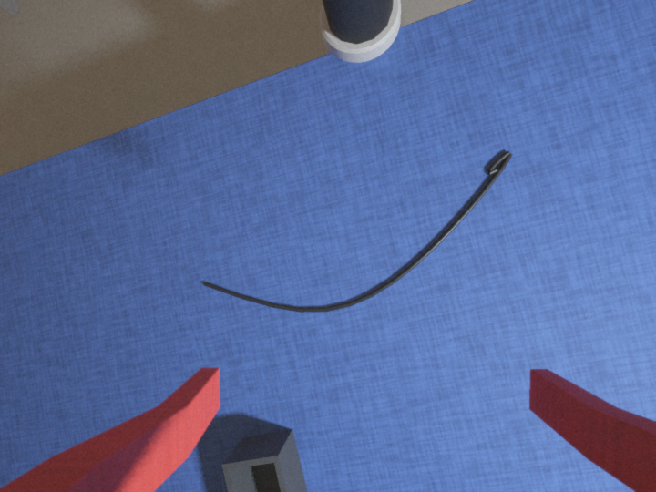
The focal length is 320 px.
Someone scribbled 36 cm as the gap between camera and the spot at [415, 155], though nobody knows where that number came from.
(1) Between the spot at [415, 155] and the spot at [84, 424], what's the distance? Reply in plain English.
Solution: Just about 54.7 cm.
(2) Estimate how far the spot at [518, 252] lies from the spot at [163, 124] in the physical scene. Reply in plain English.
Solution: Approximately 45.2 cm.
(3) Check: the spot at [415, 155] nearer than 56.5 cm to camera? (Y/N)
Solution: Y
